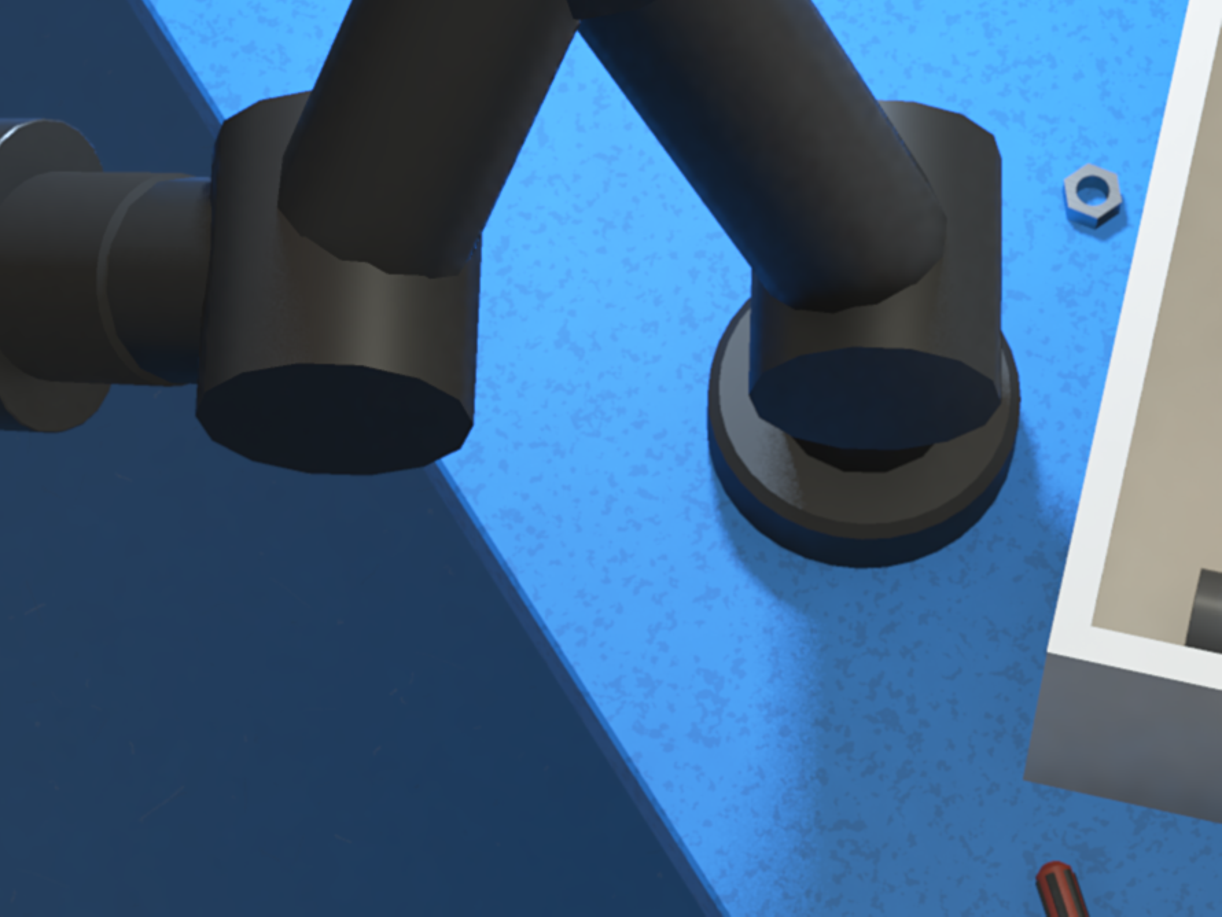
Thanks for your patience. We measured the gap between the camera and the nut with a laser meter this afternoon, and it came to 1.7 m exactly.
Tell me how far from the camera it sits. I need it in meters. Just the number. 1.7
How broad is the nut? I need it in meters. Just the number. 0.02
